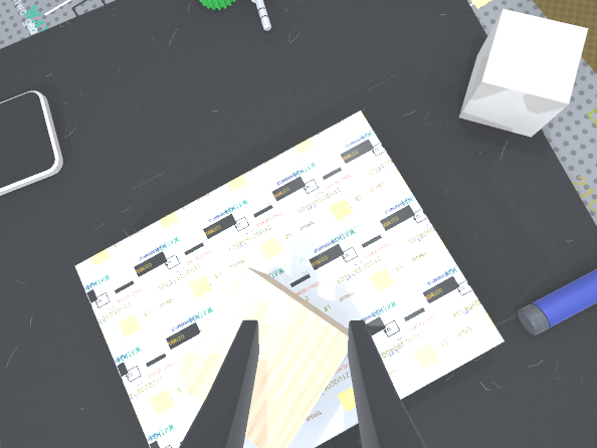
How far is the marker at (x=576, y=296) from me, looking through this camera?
25.9 centimeters.
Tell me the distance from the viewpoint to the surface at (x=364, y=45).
32.5 centimeters.
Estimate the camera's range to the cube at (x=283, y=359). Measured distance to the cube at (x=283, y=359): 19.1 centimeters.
19.1 centimeters.
